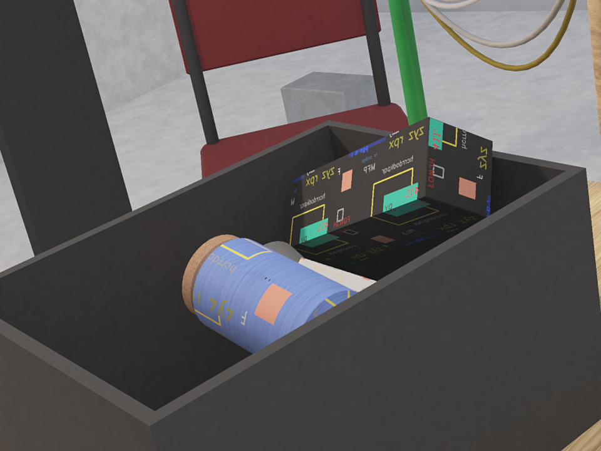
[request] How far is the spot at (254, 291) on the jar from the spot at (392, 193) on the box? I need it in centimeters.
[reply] 14.6 centimetres or so.
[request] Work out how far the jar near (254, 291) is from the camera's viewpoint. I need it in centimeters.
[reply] 81.6 centimetres from the camera.
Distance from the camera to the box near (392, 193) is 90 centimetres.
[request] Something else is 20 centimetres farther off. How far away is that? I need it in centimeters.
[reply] Going by the figure you gave, it's 110 centimetres.
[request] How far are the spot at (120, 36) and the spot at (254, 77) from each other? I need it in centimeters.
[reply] 57.7 centimetres
